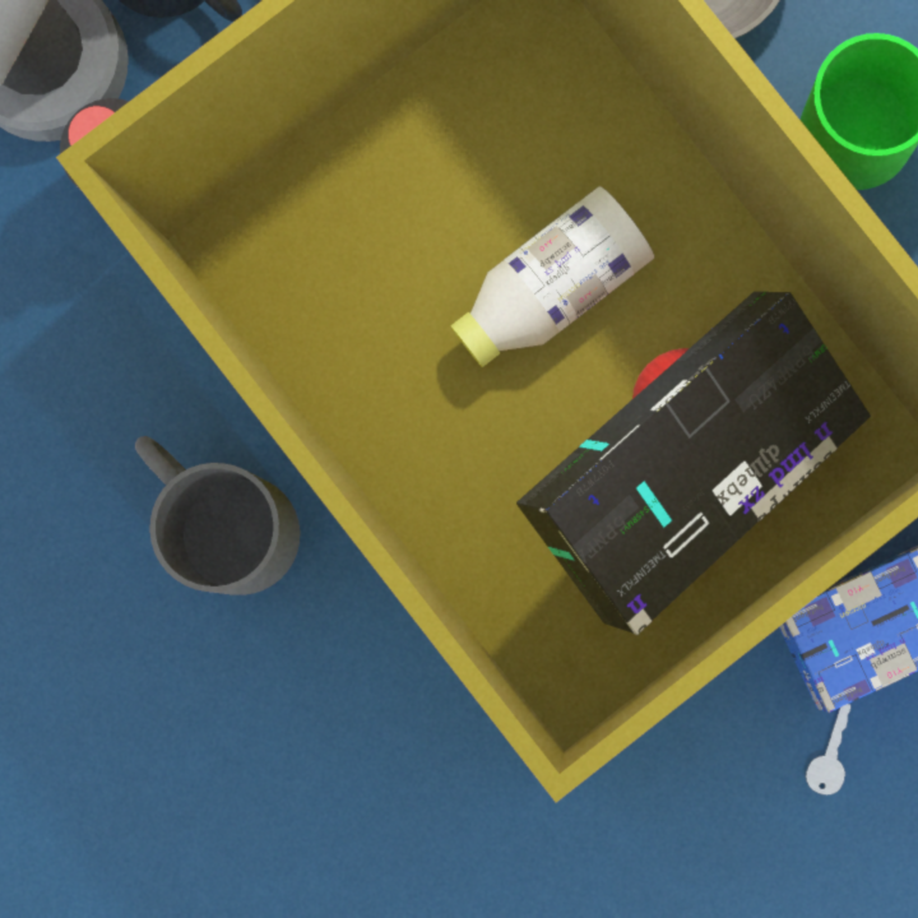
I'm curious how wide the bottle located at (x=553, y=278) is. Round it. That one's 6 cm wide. 6 cm.
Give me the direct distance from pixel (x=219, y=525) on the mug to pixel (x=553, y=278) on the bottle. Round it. Roughly 29 cm.
